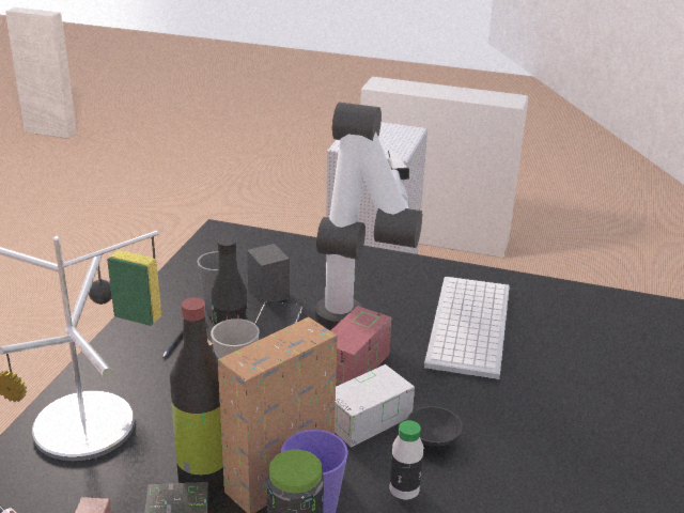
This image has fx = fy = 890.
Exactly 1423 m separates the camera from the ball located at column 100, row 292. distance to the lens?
1423 m can't be right. It looks like about 1423 millimetres.
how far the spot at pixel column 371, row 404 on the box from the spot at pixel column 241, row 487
245 millimetres
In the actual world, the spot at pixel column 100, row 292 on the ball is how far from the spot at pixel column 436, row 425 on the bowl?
577 millimetres
